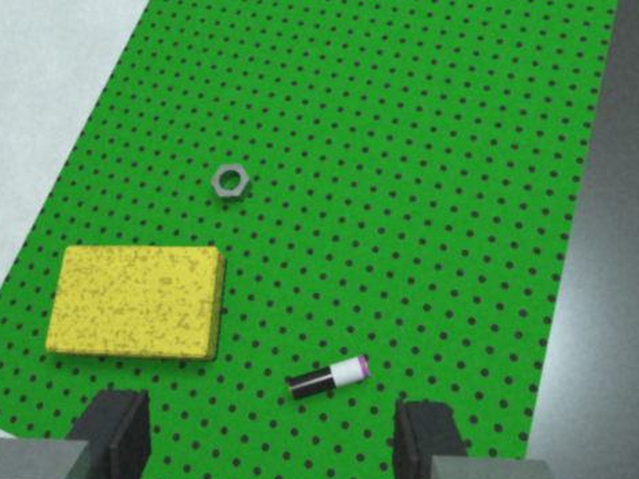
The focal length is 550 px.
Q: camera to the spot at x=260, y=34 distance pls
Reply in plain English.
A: 461 millimetres, roughly.
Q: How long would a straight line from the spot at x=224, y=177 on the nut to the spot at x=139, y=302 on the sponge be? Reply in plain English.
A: About 112 millimetres.
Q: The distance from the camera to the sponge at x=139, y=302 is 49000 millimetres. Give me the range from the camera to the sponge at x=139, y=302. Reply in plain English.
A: That 49000 millimetres doesn't fit this picture. I'd estimate 368 millimetres.
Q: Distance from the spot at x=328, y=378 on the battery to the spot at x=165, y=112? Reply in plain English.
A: 252 millimetres or so.
